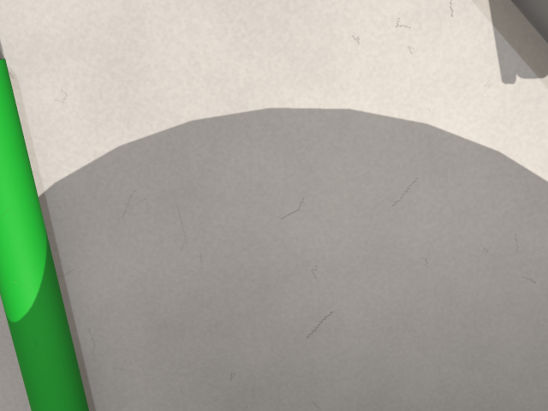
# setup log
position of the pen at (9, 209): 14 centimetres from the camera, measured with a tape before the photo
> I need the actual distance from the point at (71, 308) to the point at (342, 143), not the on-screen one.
7.8 centimetres
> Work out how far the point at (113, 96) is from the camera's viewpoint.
14.5 centimetres
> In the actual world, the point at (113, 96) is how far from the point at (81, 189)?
2.3 centimetres
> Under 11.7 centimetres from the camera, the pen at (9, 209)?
nope
